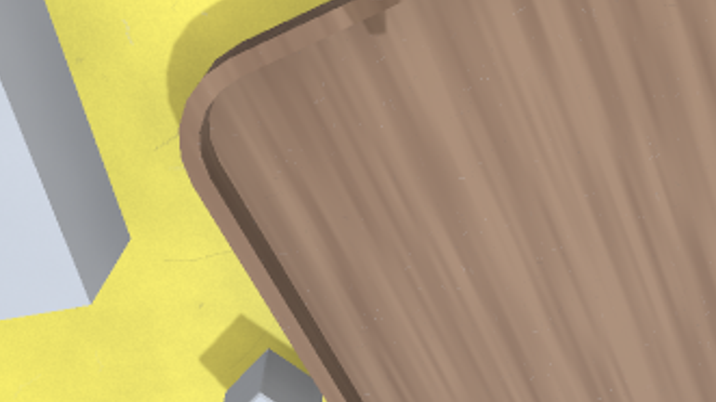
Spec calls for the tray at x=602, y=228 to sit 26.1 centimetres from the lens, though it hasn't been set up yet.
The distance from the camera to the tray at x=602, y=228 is 21.1 centimetres.
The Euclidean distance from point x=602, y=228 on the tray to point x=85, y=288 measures 13.5 centimetres.
